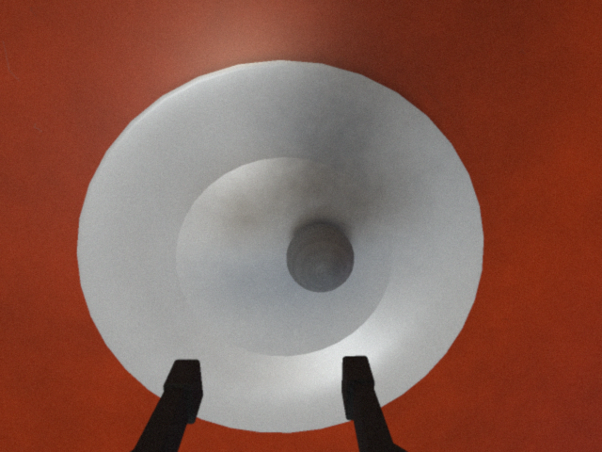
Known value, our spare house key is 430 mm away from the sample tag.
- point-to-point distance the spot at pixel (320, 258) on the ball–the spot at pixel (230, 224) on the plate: 69 mm
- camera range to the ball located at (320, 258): 221 mm
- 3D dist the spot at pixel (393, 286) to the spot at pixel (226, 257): 120 mm
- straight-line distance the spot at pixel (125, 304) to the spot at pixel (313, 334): 133 mm
